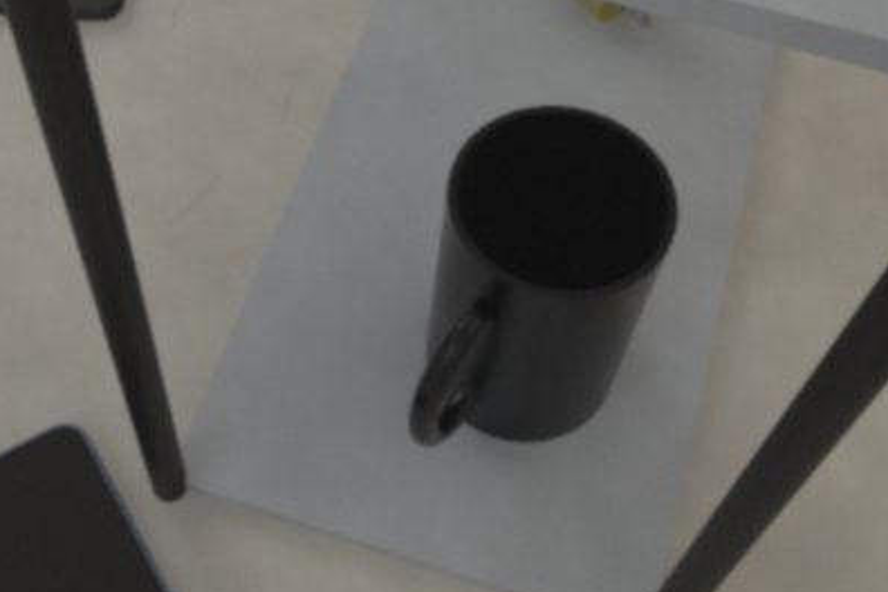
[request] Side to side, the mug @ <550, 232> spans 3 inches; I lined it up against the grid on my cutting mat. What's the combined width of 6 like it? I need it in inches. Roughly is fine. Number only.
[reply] 18
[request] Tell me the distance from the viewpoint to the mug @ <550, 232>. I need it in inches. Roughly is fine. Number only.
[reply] 22
